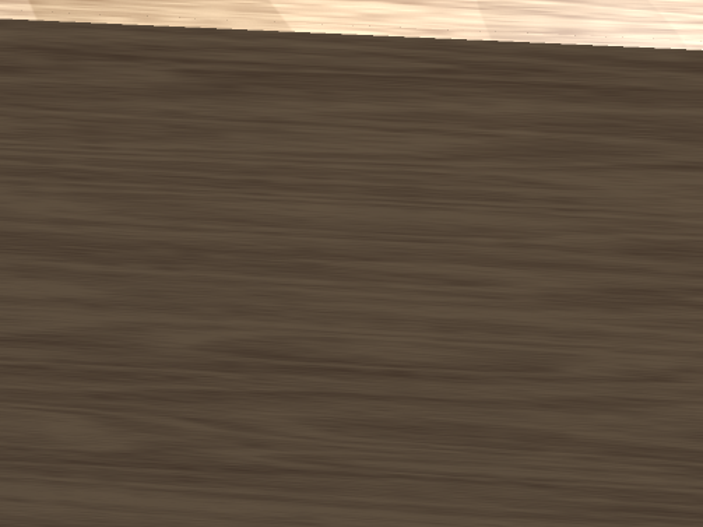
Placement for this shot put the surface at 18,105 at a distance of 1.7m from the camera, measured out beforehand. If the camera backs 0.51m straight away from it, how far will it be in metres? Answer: 2.21m
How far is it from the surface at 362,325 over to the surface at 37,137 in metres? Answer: 0.17m
